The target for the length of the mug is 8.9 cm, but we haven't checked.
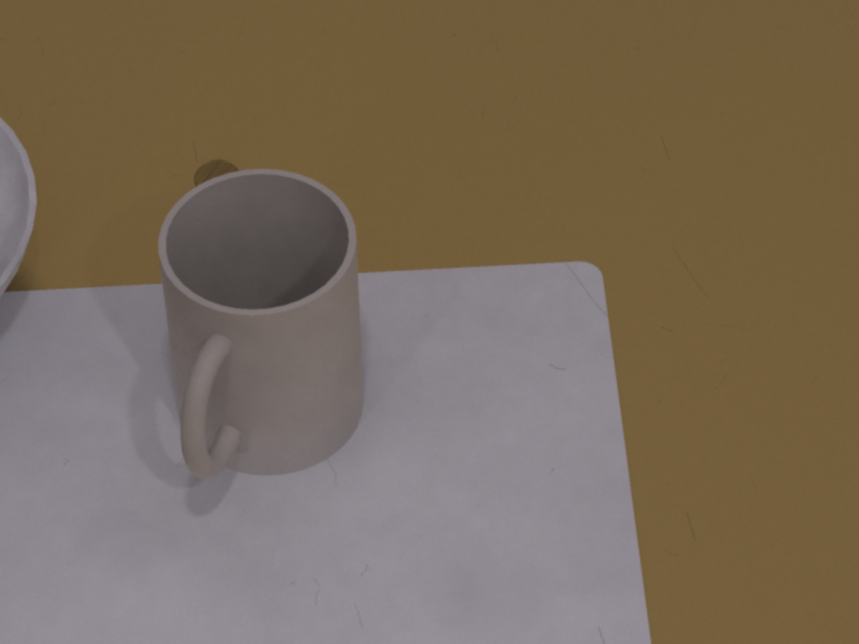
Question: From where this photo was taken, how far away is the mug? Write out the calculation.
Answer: Physical span ~ 12.8 cm
Opposite edges: (252, 168), (273, 475)
Apparent span = sqrt((273 - 252)**2 + (475 - 168)**2) = 308 px
Focal length ~ 2890 px
Distance = focal length * physical span / apparent span = 2890 * 12.8 / 308 = 120.1 cm
